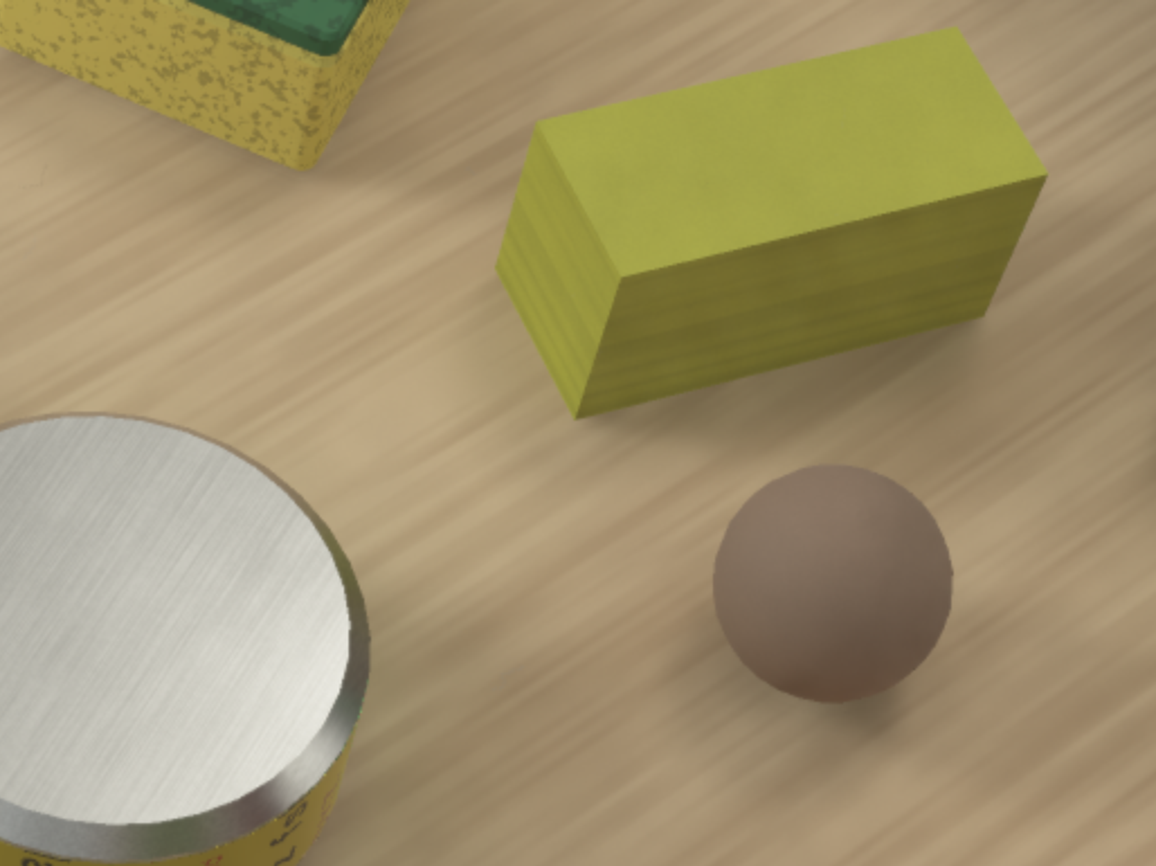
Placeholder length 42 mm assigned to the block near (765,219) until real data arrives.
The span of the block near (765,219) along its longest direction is 96 mm.
